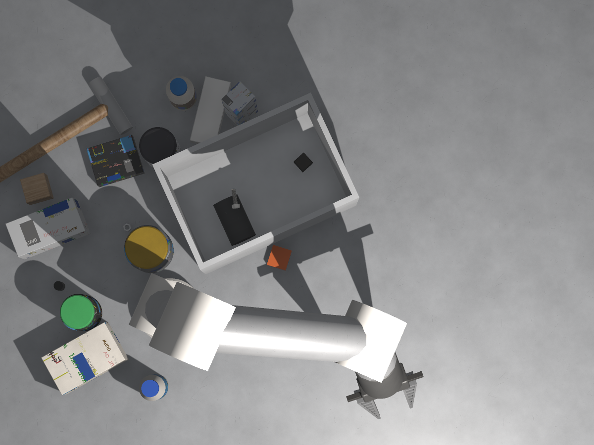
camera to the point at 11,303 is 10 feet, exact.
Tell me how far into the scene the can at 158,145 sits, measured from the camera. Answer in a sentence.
The can at 158,145 is at a depth of 9.7 feet.
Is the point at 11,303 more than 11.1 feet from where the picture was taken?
no
